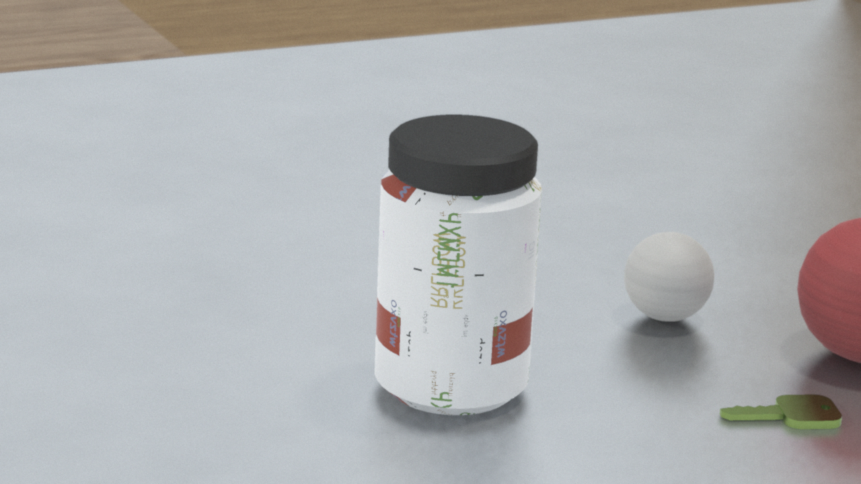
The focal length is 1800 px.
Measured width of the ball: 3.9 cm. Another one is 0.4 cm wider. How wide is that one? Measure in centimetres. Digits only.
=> 4.3
